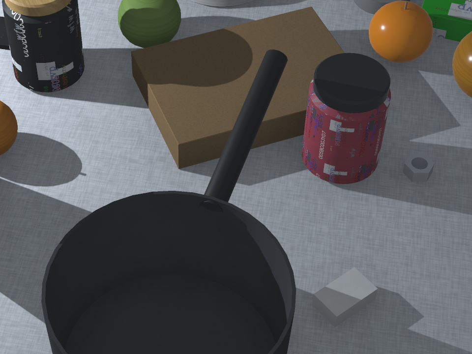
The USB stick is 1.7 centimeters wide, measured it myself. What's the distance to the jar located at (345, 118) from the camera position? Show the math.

Physical size ≈ 7.5 cm
Edge pixels: (306, 111), (385, 125)
Size in pixels = √((385 − 306)² + (125 − 111)²) = 80 px
Focal length ≈ 1030 px
Distance = focal length × physical size / size in pixels = 1030 × 7.5 / 80 = 96.6 cm
